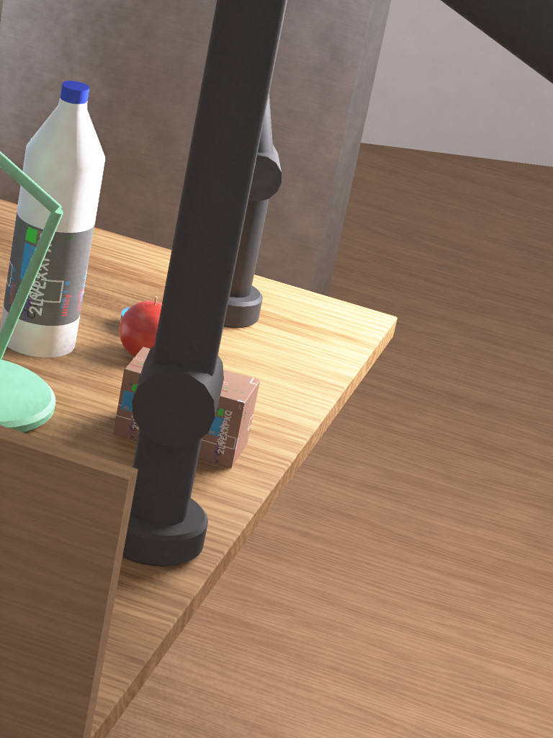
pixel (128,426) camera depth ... 232 centimetres.
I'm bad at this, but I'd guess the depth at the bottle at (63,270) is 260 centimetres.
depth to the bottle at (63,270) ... 242 centimetres.
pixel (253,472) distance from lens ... 231 centimetres.
